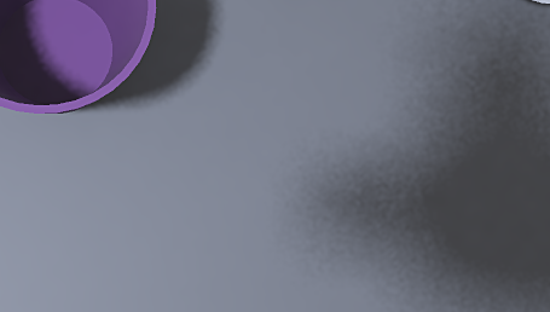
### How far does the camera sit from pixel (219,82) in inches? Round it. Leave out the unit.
16

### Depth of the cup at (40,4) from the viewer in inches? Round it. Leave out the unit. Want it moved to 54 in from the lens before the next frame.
15

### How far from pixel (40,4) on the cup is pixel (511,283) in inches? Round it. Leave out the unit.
10

